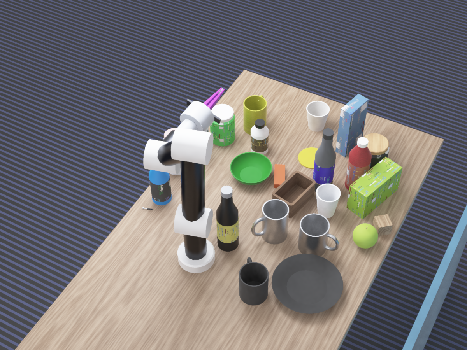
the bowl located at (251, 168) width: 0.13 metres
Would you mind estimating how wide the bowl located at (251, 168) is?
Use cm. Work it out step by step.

Physical span ≈ 13.0 cm (given)
Answer: 13.0 cm
